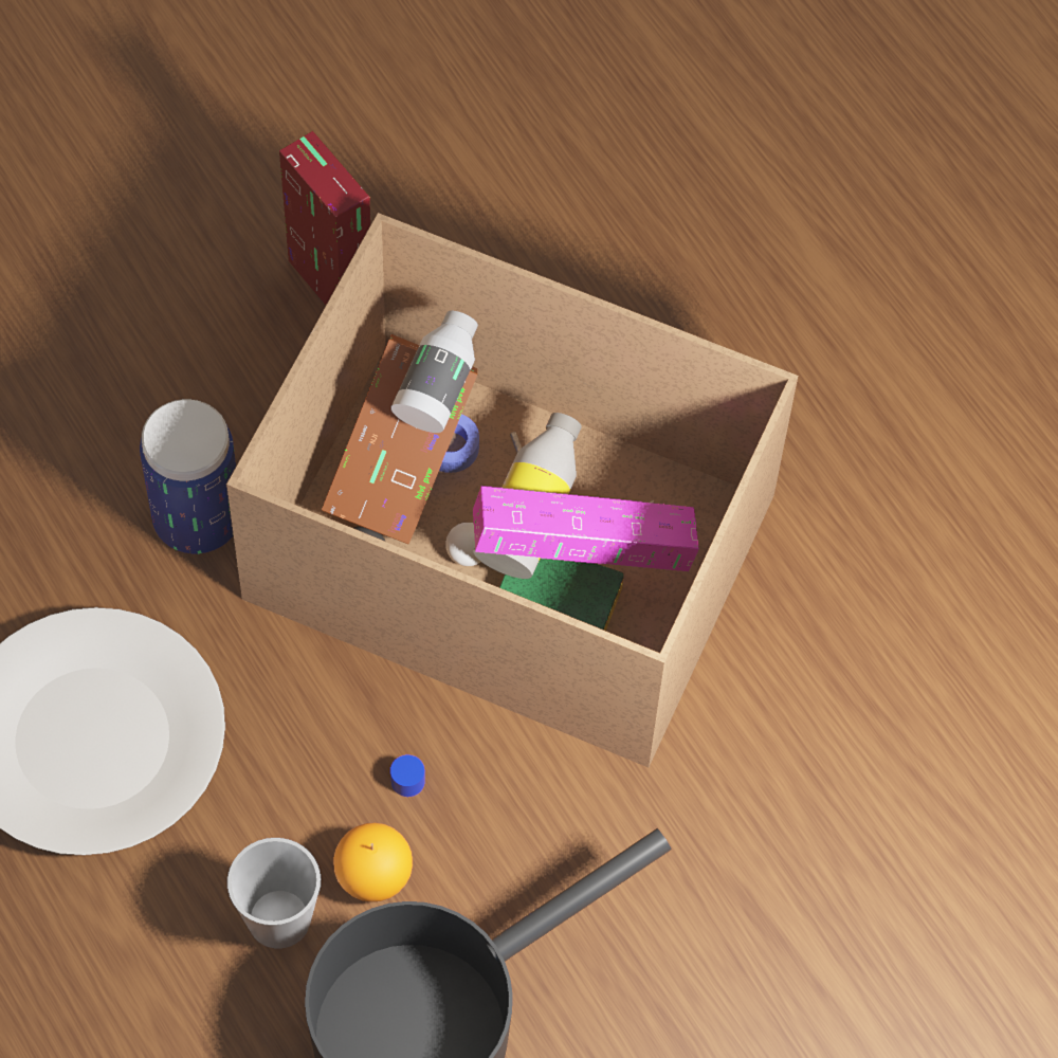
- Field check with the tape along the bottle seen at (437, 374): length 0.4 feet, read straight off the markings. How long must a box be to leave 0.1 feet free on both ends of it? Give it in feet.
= 0.6
